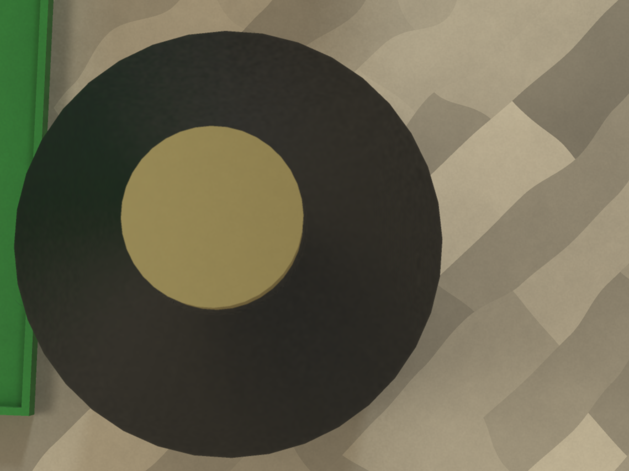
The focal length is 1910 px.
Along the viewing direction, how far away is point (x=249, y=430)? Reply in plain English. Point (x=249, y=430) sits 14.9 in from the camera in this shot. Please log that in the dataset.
I'll go with the given 14.9 in.
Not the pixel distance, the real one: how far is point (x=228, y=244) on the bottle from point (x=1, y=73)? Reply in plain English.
It comes to 12.9 in.
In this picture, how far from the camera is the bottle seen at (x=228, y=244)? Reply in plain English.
The camera is 12.3 in from the bottle seen at (x=228, y=244).
